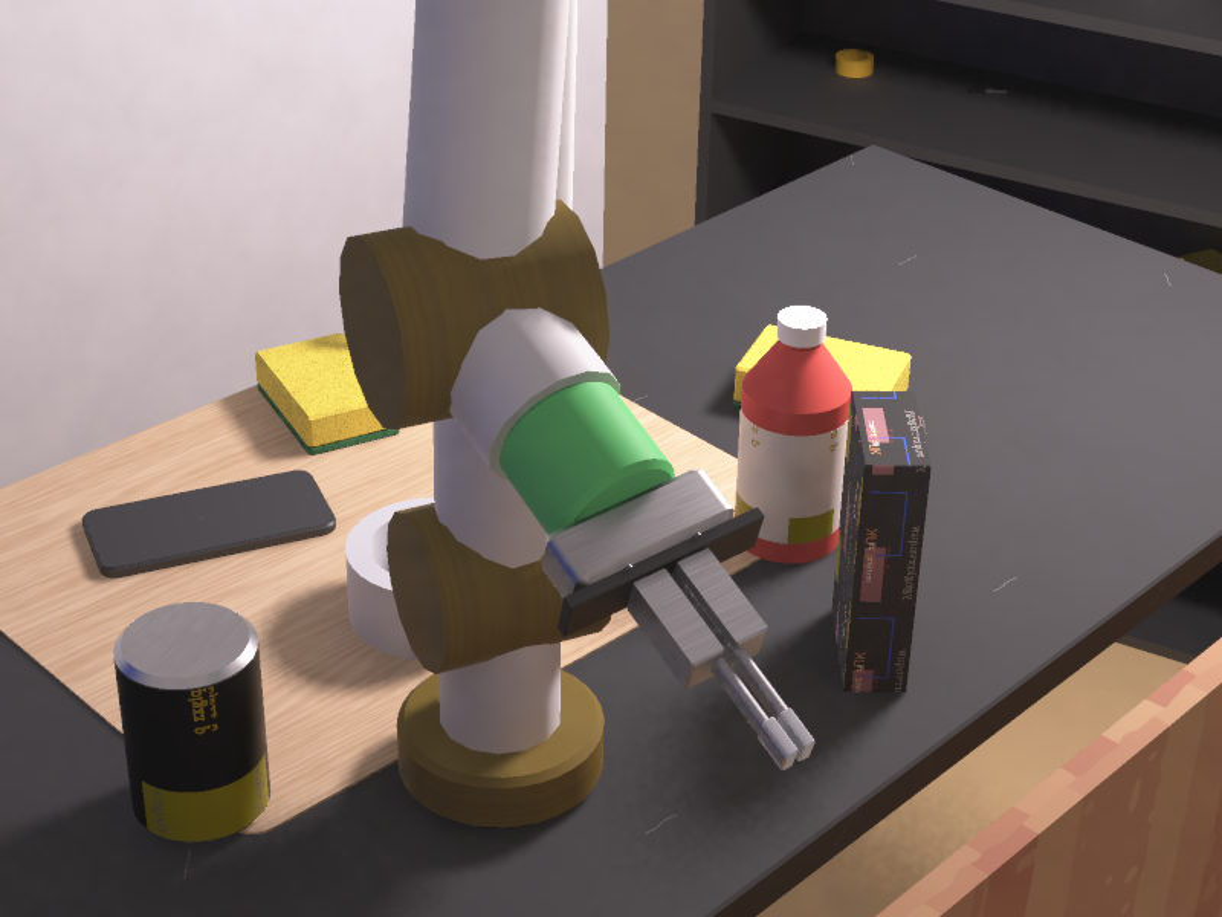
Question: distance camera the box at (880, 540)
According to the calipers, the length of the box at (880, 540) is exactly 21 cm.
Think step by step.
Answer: True size = 21.0 cm, as given
Opposite edges: (868, 692), (894, 392)
Size in the image = sqrt((894 - 868)^2 + (692 - 392)^2) = 301 px
Focal length ≈ 2210 px
Depth = focal length * true size / size in the image = 2210 * 21.0 / 301 = 154.2 cm
